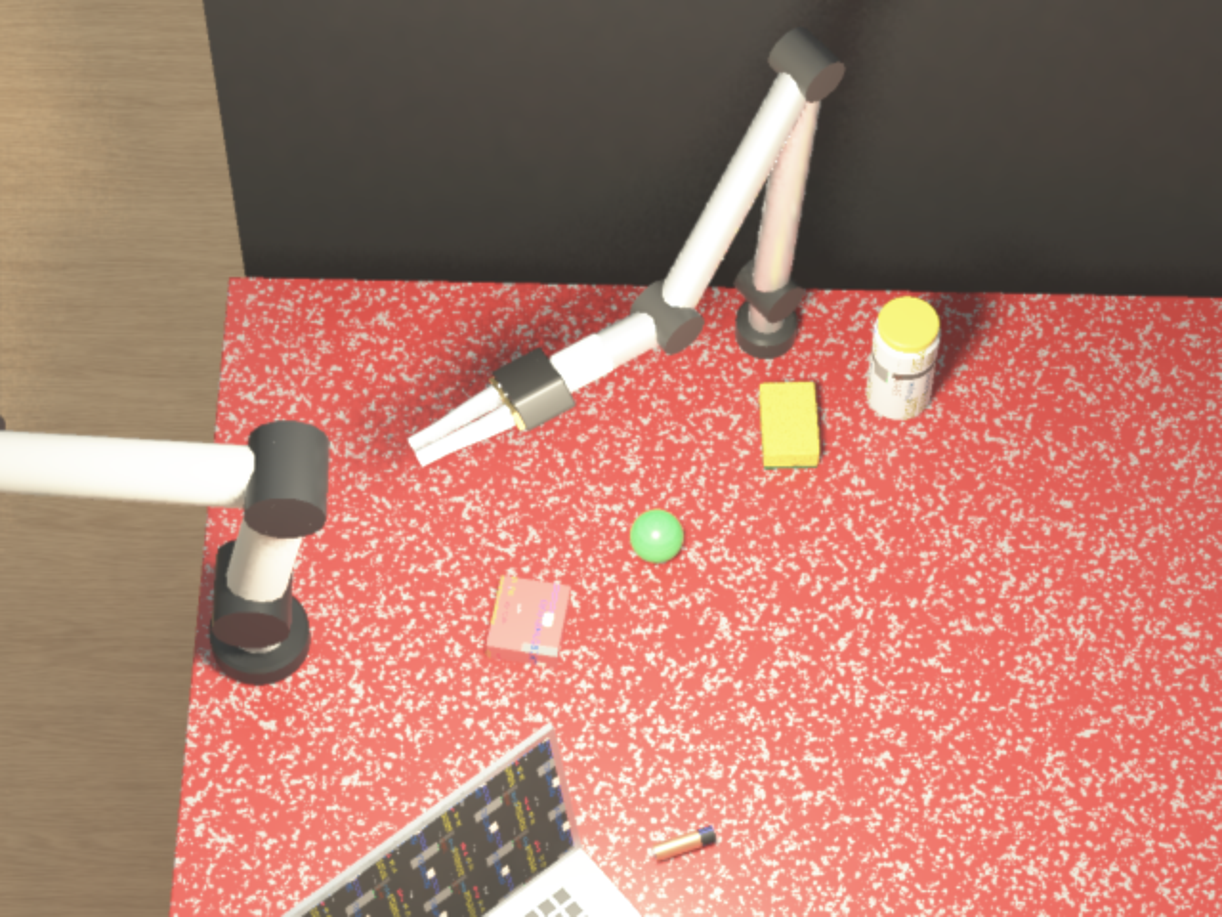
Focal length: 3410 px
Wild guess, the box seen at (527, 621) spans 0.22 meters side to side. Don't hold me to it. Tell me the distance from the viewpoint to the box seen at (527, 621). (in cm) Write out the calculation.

Actual size ≈ 7.4 cm
Opposite edges: (494, 614), (563, 628)
Apparent size = √((563 − 494)² + (628 − 614)²) = 70 px
Distance = focal length × actual size ÷ apparent size = 3410 × 7.4 ÷ 70 = 360.5 cm
